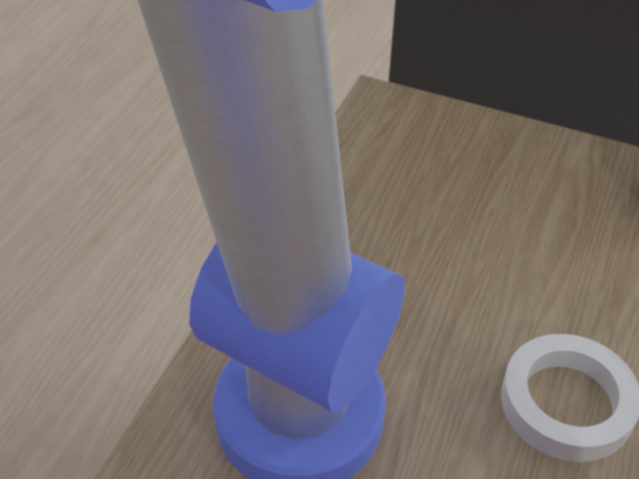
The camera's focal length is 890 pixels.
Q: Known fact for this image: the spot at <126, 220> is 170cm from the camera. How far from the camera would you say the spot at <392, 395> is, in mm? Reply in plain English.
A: Relative to the camera, the spot at <392, 395> sits at a depth of 642 mm.
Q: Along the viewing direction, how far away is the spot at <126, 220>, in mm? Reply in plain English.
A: The z-distance from the camera to the spot at <126, 220> is 1700 mm.
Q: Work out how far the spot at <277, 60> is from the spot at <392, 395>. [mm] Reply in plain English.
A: The Euclidean distance from the spot at <277, 60> to the spot at <392, 395> measures 368 mm.
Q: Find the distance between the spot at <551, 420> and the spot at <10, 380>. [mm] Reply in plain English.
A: The vector from the spot at <551, 420> to the spot at <10, 380> has a length of 1074 mm.
